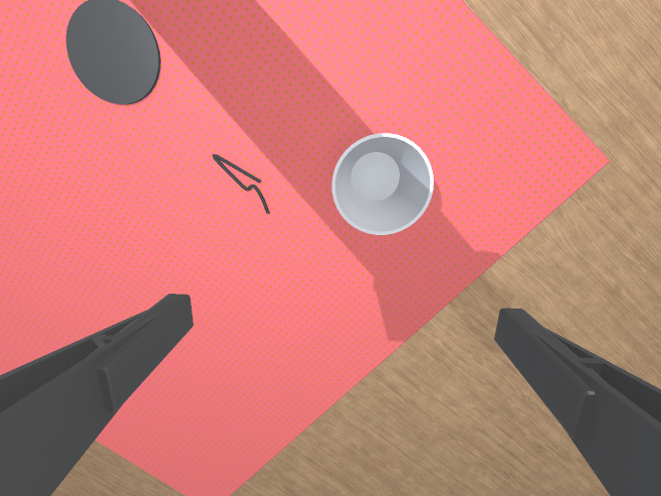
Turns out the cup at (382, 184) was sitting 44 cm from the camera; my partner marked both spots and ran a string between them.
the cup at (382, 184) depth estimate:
44 cm
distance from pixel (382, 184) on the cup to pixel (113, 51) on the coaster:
41.3 cm
